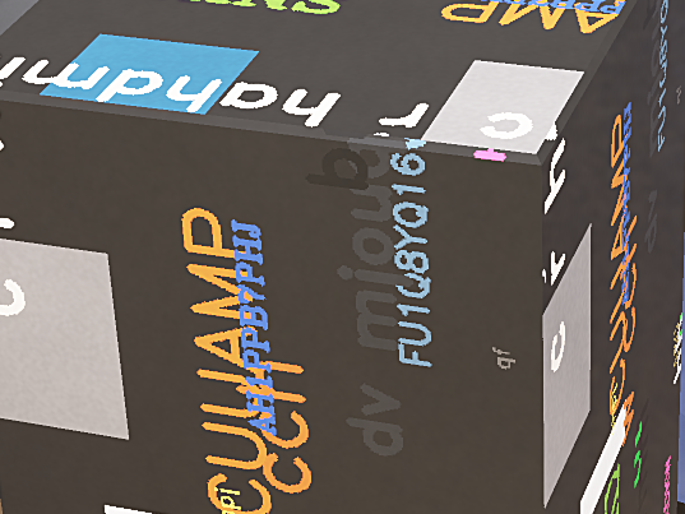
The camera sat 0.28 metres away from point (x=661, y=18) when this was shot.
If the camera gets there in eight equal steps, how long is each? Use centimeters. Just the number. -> 3.5
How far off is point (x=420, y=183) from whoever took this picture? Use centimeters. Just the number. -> 23.8
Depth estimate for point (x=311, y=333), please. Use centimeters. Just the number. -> 25.3
